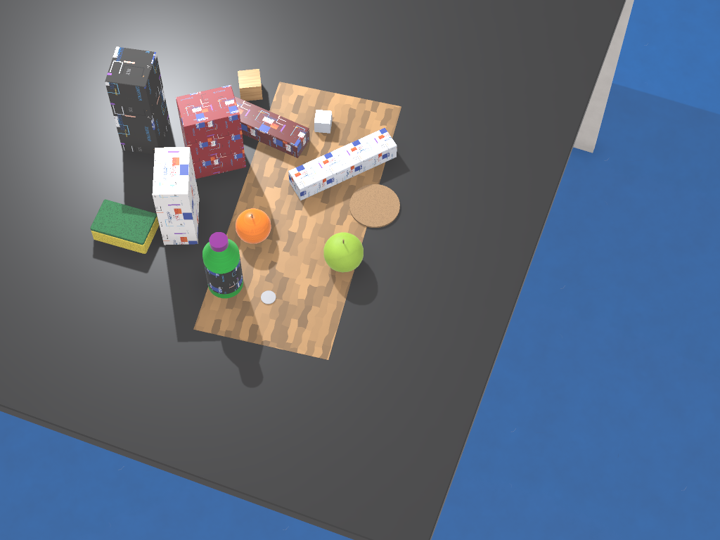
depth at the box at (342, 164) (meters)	2.4
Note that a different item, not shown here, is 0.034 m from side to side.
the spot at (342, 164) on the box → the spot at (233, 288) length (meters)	0.3
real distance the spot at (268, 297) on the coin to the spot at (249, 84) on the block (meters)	0.4
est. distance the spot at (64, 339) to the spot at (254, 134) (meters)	0.5
